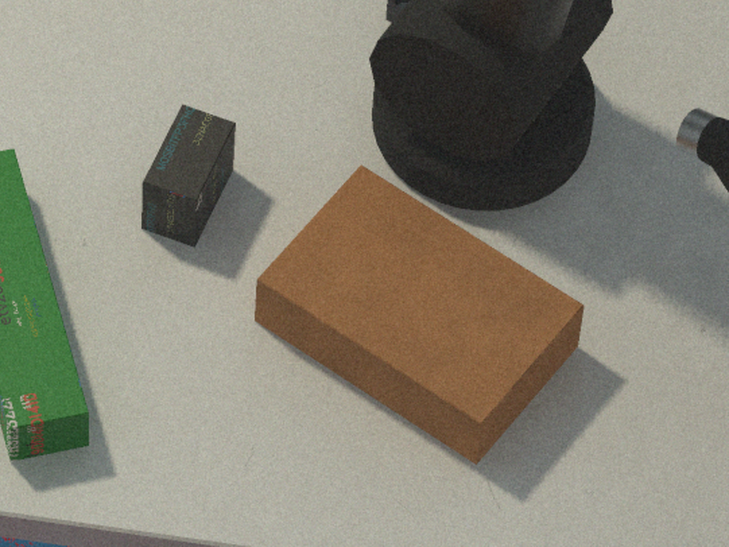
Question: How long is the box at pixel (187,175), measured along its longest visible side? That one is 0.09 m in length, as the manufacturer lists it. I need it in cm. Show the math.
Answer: Actual size = 9.0 cm, as given
Answer: 9.0 cm
